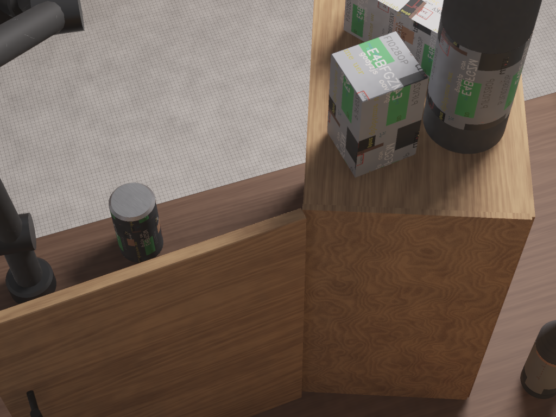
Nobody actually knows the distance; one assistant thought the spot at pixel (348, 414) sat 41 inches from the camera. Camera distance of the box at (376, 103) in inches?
The camera is 38.3 inches from the box at (376, 103).
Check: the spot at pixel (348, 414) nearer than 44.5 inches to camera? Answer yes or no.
no
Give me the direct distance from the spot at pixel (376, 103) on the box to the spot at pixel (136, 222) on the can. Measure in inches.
That's roughly 22.2 inches.
